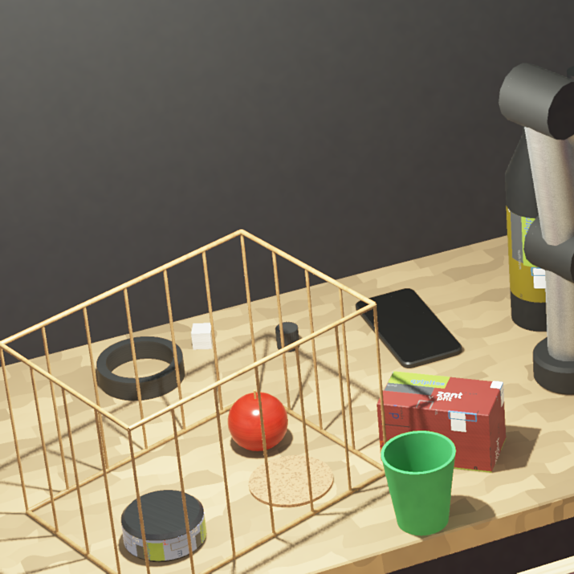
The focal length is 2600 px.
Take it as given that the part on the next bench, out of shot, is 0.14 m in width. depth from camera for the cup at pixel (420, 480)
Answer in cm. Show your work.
True size ≈ 6.5 cm
Opposite edges: (387, 483), (451, 483)
Apparent size = 451 - 387 = 64 px
Depth = focal length · true size / apparent size = 2600 · 6.5 / 64 = 264.1 cm
